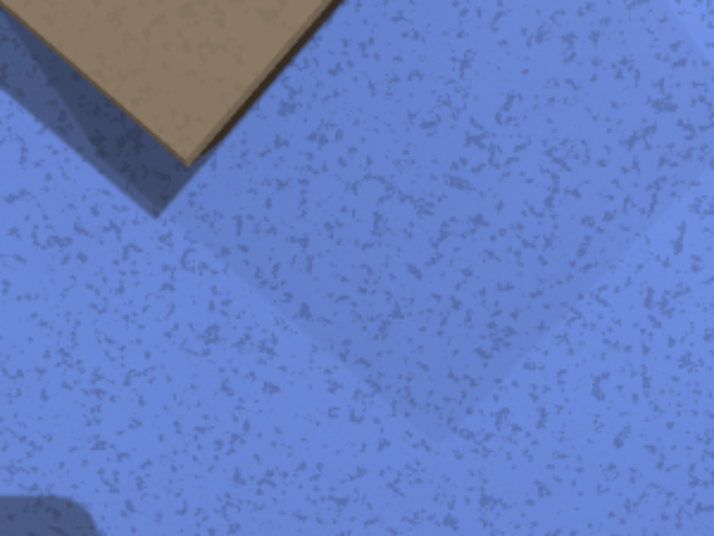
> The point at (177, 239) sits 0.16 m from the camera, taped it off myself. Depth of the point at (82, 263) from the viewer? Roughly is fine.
roughly 0.16 m
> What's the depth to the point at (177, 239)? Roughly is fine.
0.16 m
